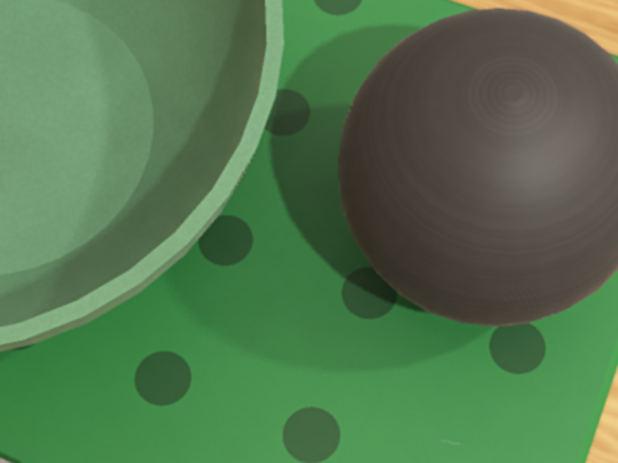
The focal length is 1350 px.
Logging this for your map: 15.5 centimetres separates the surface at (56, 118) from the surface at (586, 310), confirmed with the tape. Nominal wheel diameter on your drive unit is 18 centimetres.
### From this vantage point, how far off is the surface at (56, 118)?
about 37.9 centimetres

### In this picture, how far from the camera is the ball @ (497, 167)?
about 29.5 centimetres

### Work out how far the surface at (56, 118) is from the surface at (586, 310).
15.5 centimetres

